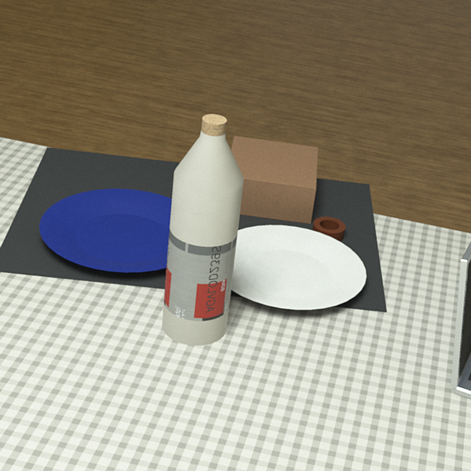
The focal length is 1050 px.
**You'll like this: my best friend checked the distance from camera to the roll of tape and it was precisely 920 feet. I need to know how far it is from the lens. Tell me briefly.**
I think there's been a mix-up: it looks like 5.6 feet, not 920 feet.

